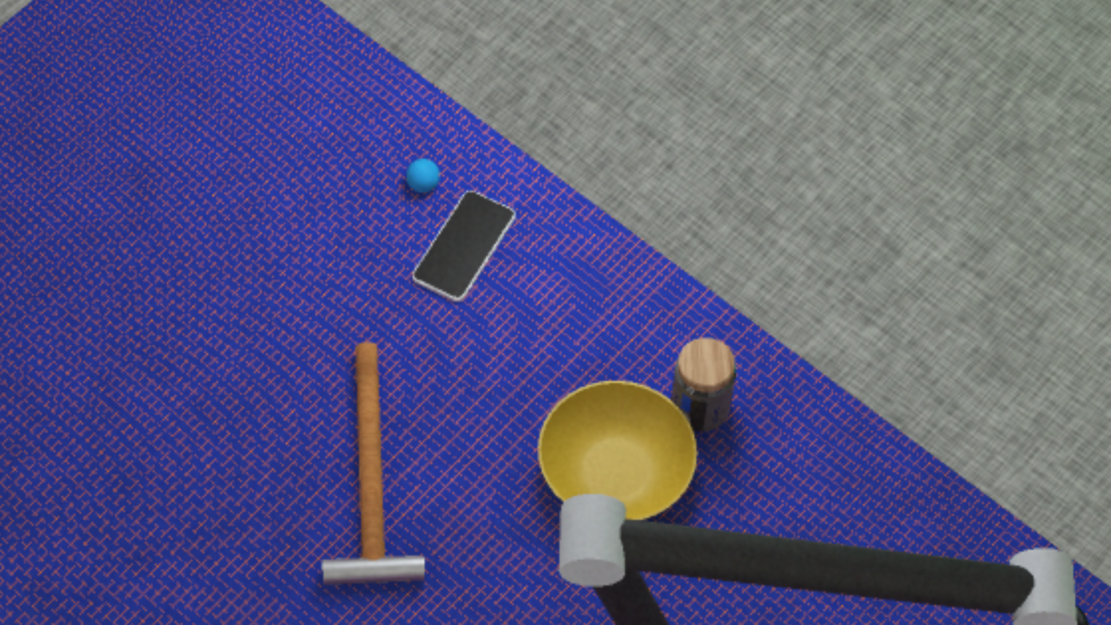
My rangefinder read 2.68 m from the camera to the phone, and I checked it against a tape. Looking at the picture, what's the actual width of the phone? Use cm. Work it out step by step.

Depth = 268.0 cm (as stated)
Endpoints: (441, 231), (487, 261)
Apparent size = sqrt((487 - 441)^2 + (261 - 231)^2) = 55 px
Focal length: about 2770 px
Actual size = depth * apparent size / focal length = 268.0 * 55 / 2770 = 5.3 cm
